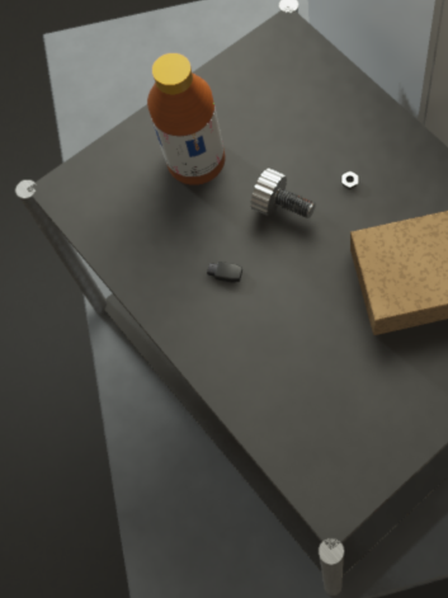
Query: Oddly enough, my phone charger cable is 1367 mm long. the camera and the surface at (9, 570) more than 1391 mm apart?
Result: Yes.
